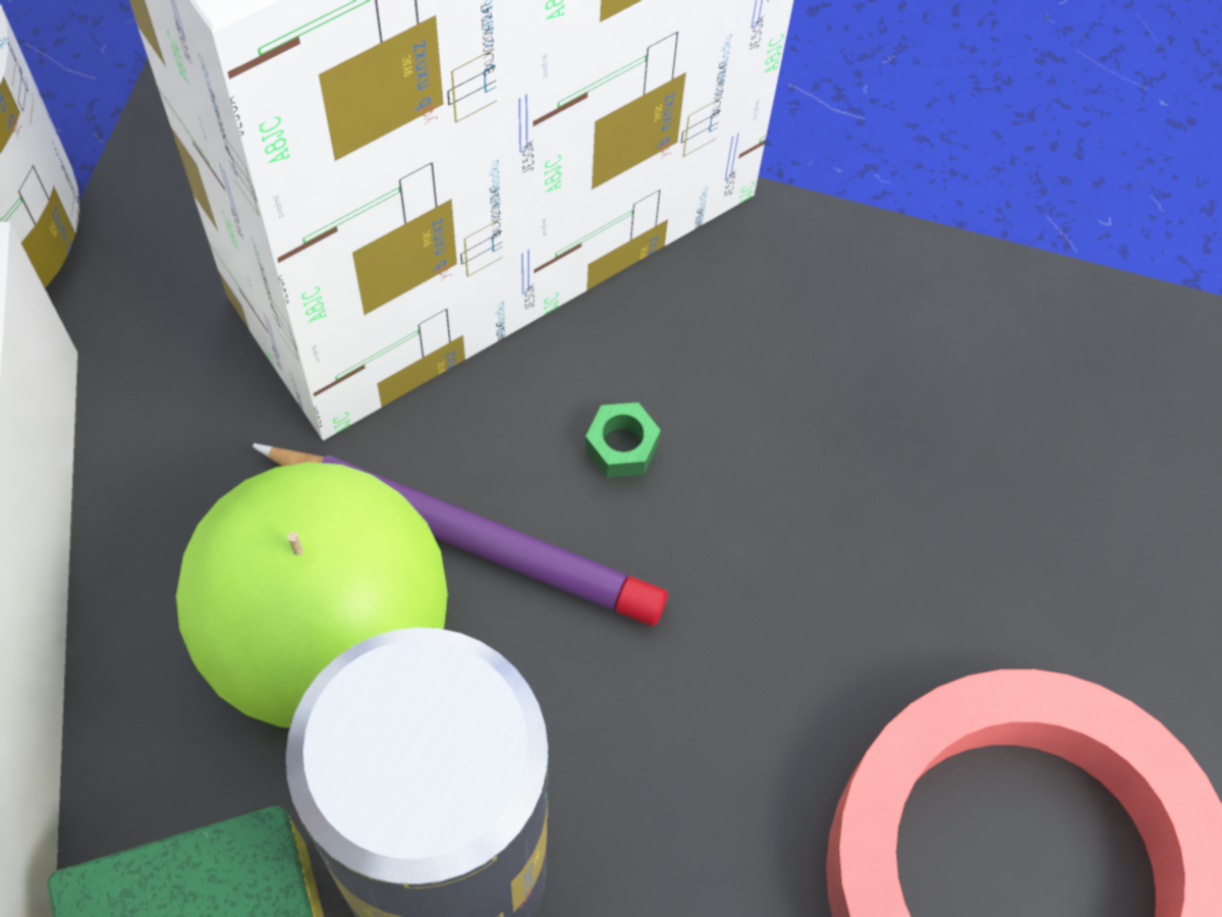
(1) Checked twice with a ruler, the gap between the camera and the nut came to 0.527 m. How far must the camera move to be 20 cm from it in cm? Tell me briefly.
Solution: It works out to 32.7 cm.
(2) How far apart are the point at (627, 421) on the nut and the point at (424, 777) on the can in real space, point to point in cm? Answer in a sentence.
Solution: The vector from the point at (627, 421) on the nut to the point at (424, 777) on the can has a length of 19.6 cm.
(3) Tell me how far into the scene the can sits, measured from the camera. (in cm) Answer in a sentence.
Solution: The distance from the camera to the can is 35.1 cm.
